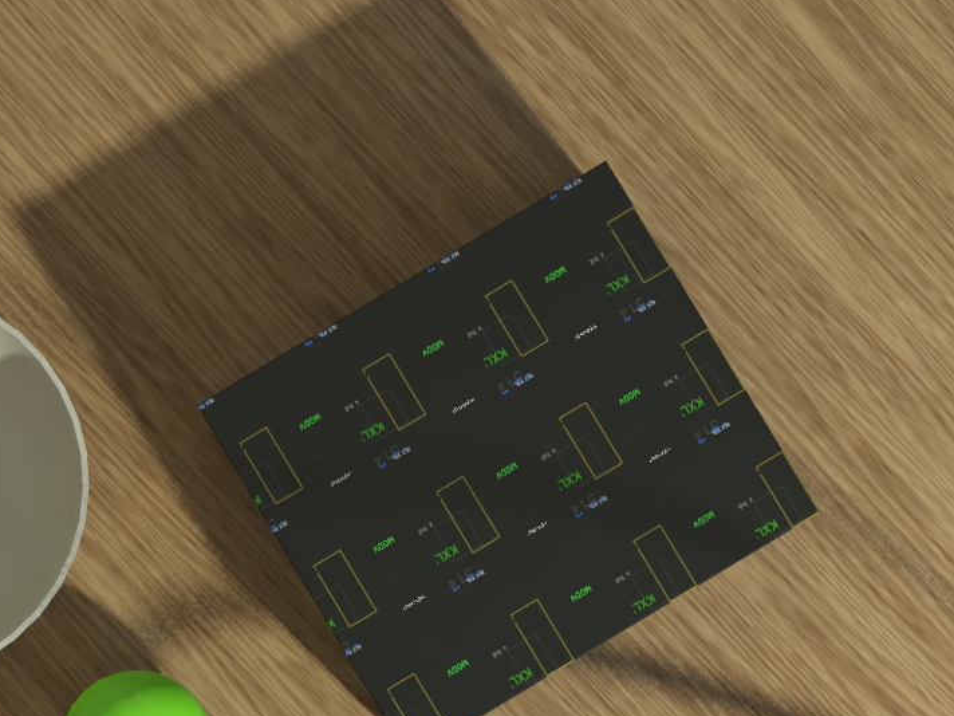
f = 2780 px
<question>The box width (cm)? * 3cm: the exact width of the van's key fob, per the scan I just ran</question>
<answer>23cm</answer>
